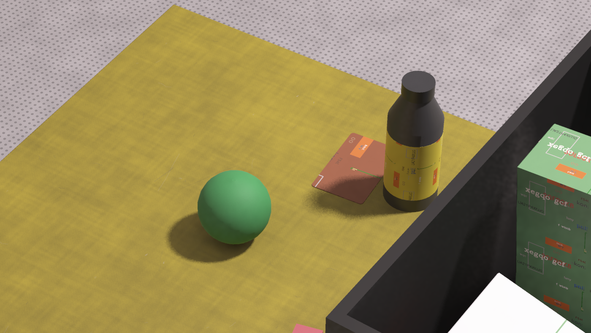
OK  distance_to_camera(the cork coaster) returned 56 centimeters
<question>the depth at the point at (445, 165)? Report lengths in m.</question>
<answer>1.62 meters</answer>
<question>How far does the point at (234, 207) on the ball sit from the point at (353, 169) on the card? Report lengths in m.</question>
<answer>0.17 meters</answer>
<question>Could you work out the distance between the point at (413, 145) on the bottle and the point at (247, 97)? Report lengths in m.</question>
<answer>0.24 meters</answer>
